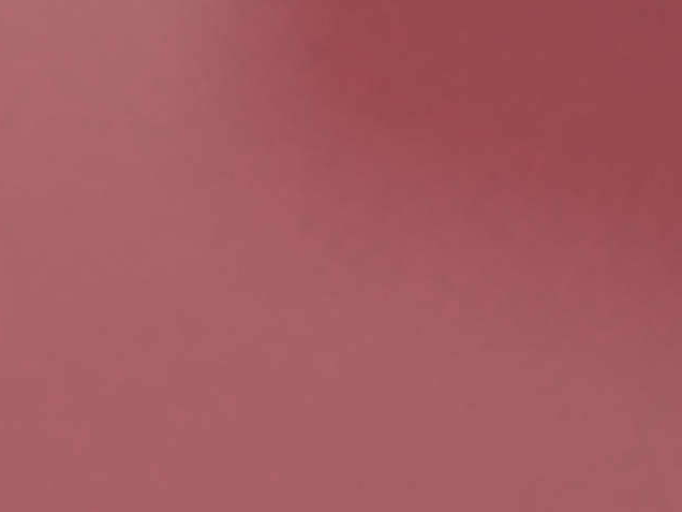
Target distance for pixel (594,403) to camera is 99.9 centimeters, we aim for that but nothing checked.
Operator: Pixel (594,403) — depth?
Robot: 29.5 centimeters
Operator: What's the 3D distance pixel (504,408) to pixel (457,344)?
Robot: 1.6 centimeters
